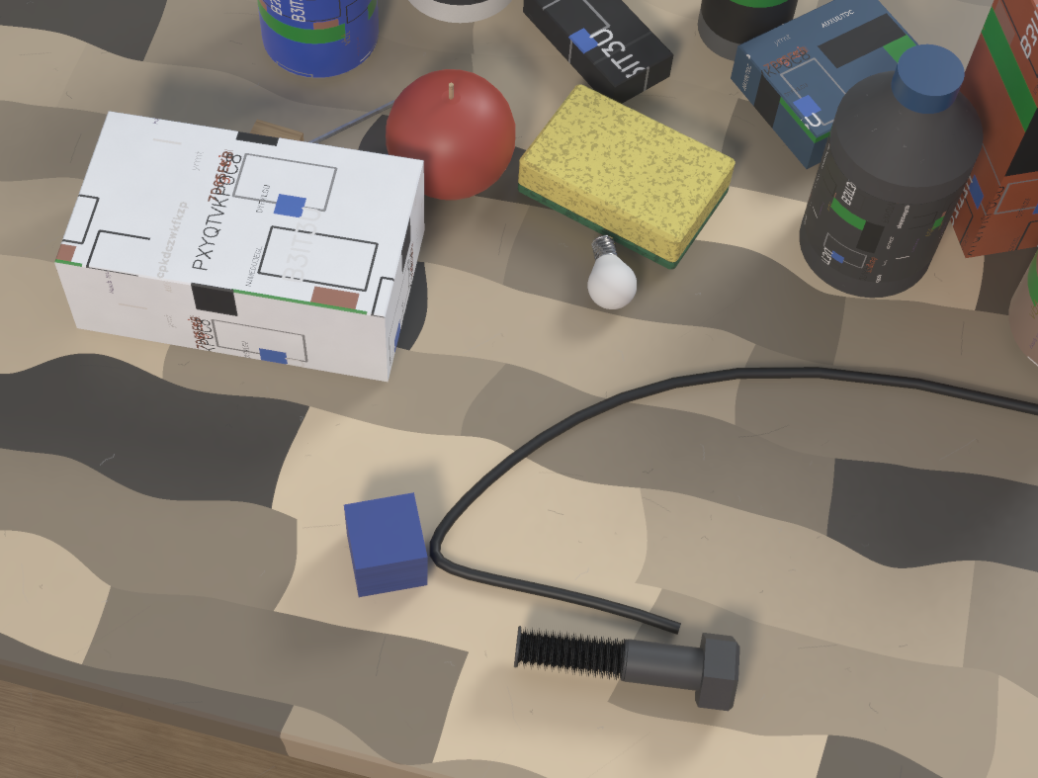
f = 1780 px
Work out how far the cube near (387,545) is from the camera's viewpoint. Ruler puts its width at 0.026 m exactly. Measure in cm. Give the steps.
True size ≈ 2.6 cm (your figure)
Opposite edges: (350, 551), (422, 538)
Apparent size = √((422 − 350)² + (551 − 538)²) = 73 px
Depth = focal length × true size ÷ apparent size = 1780 × 2.6 ÷ 73 = 63.4 cm
